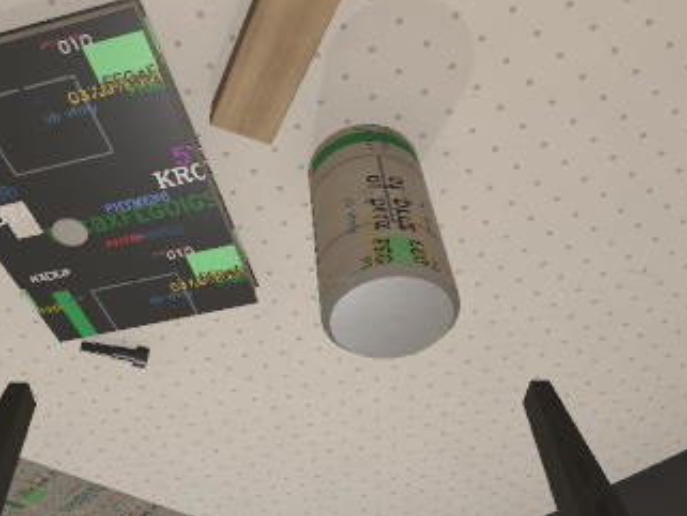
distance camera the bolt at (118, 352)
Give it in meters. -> 0.495
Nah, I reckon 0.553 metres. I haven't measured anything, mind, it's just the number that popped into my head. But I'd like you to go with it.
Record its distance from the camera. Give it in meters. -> 0.495
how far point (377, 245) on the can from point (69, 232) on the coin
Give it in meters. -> 0.203
